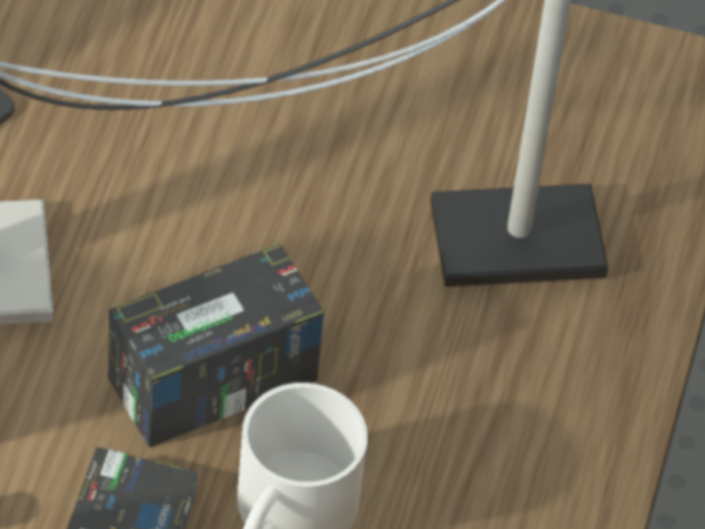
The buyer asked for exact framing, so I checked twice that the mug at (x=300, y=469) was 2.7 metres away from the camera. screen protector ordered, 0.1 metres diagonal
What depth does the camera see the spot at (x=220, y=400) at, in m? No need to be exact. 2.7 metres
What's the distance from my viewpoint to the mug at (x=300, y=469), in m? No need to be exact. 2.7 metres
